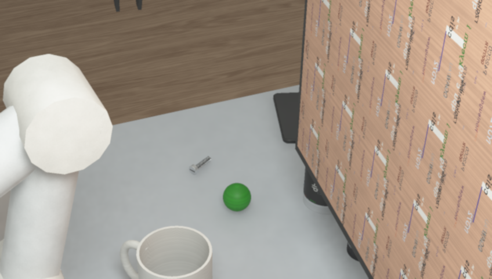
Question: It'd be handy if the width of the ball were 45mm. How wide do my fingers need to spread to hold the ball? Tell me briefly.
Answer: The span of the ball from edge to edge is 38mm.

